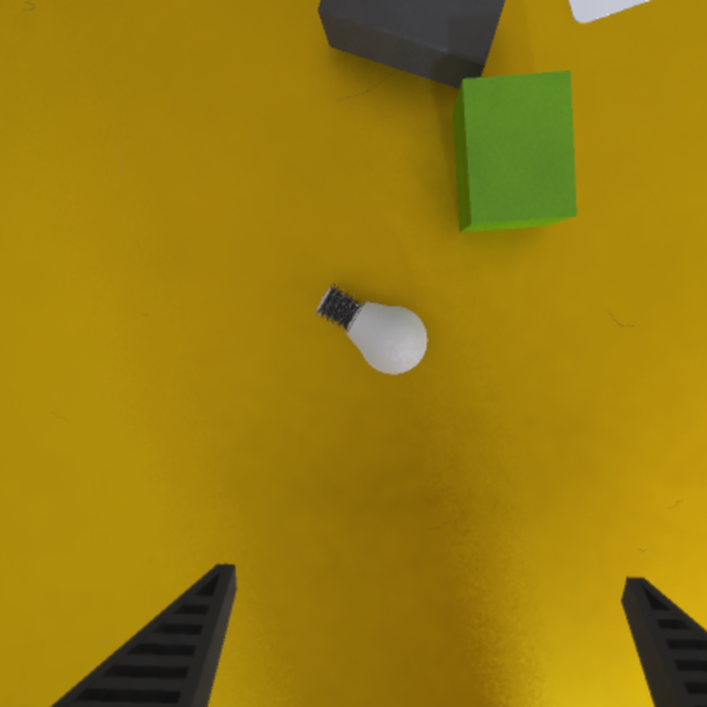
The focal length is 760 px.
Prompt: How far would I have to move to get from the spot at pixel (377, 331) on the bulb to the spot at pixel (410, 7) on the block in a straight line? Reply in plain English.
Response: approx 9 cm

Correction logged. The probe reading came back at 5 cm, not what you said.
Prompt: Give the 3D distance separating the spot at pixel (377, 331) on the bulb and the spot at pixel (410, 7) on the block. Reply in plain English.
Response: 5 cm, as you mentioned.

